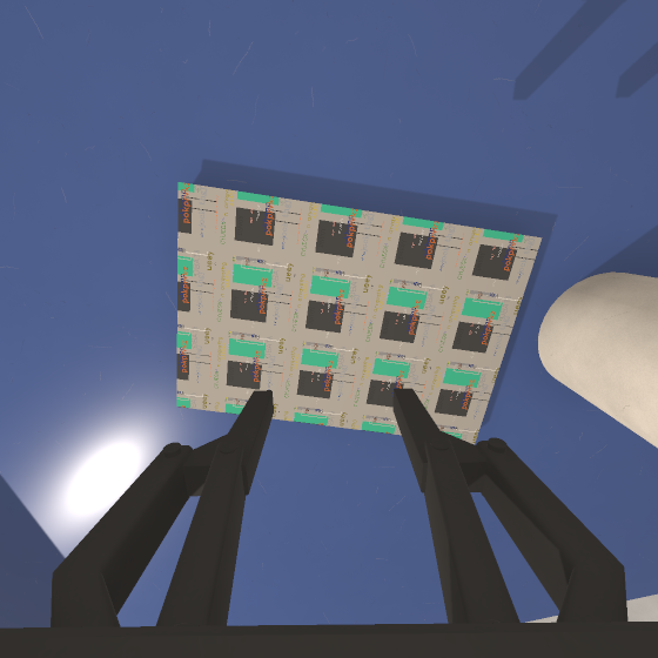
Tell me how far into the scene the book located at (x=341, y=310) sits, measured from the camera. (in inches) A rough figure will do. 9 inches
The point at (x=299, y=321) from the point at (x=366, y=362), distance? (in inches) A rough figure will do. 2 inches
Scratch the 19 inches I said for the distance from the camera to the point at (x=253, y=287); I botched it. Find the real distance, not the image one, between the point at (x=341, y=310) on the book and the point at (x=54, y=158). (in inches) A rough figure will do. 8 inches
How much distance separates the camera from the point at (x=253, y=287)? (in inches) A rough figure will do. 9 inches
